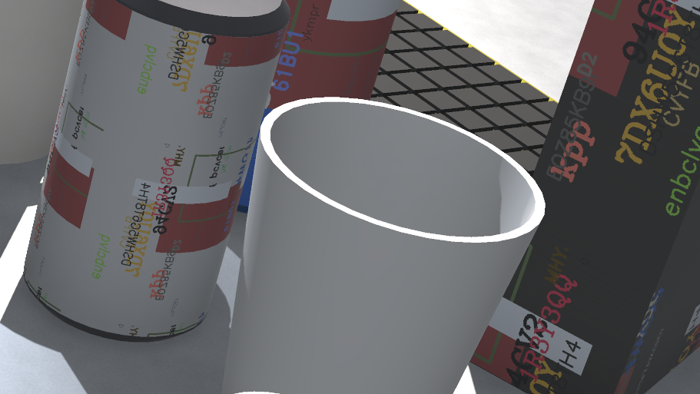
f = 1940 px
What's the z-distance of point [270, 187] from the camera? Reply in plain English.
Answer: Estimated at 546 mm.
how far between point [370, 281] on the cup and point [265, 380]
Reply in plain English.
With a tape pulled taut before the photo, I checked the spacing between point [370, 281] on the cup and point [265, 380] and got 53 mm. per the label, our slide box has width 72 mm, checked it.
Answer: It's 53 mm.
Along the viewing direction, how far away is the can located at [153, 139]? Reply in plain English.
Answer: 618 mm.
